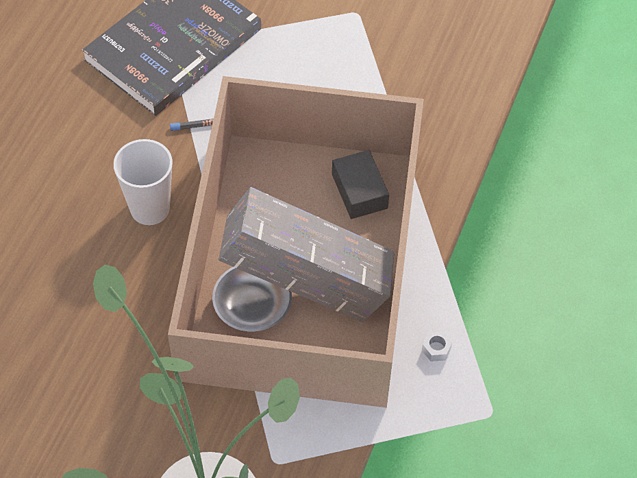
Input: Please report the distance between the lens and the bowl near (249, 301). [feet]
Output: about 6 ft
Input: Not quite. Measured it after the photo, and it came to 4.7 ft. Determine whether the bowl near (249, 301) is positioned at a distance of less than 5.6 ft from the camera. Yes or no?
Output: yes
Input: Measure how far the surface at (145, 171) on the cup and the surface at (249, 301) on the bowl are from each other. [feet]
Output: about 0.6 ft
